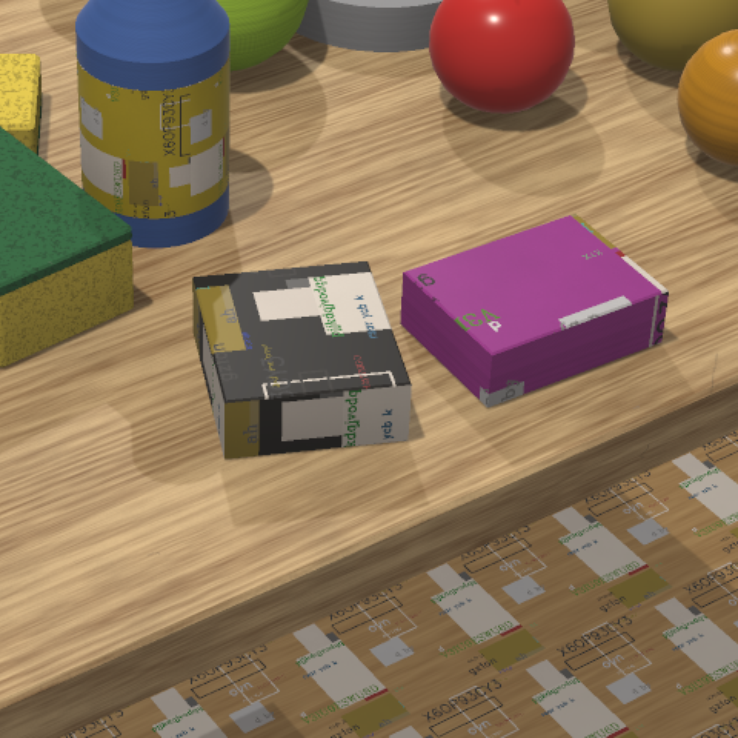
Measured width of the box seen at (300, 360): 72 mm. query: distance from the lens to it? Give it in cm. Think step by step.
Physical span = 7.2 cm (from the question)
Edges: (202, 368), (397, 348)
Span in the image = sqrt((397 - 202)^2 + (368 - 348)^2) = 196 px
Focal length ≈ 2380 px
Distance = focal length * physical span / span in the image = 2380 * 7.2 / 196 = 87.4 cm
